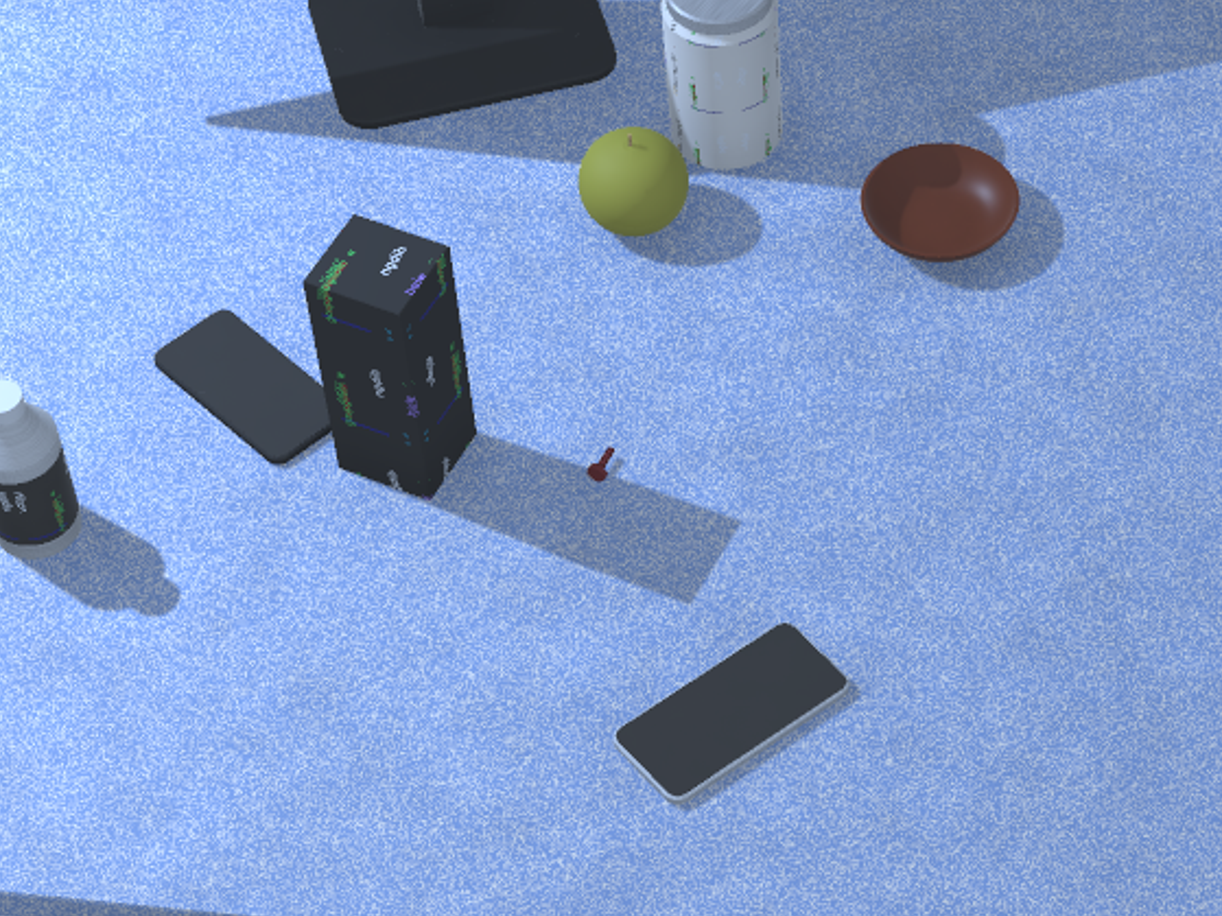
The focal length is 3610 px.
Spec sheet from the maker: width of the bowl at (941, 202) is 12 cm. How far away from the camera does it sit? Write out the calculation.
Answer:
Physical size = 12.0 cm, as given
Endpoints: (862, 202), (1017, 202)
Apparent size = 1017 - 862 = 155 px
Depth = focal length × physical size / apparent size = 3610 × 12.0 / 155 = 279.5 cm
